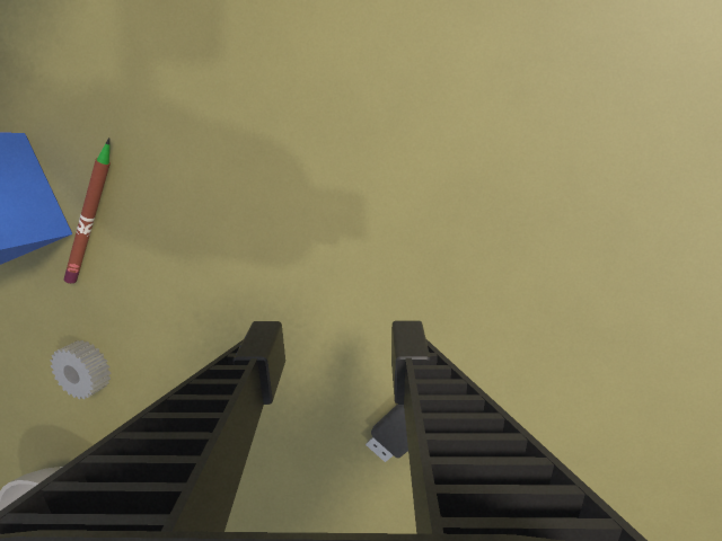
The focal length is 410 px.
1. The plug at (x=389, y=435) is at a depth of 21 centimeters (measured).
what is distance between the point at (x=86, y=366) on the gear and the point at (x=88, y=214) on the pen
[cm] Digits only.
10.4
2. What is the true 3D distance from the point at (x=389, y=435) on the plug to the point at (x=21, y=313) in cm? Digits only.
28
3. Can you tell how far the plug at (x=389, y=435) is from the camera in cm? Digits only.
21
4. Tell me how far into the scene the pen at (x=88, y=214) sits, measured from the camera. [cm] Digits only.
23.7
